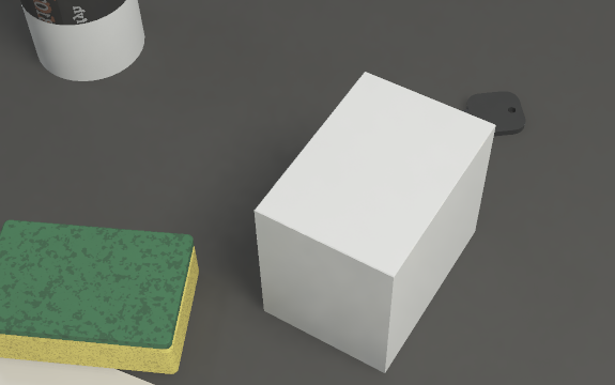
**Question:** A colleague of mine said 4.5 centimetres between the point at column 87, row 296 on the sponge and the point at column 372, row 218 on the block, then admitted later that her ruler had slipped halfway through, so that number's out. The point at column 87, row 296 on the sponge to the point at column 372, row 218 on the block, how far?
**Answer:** Roughly 12.9 centimetres.

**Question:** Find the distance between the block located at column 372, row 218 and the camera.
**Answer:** Roughly 39.3 centimetres.

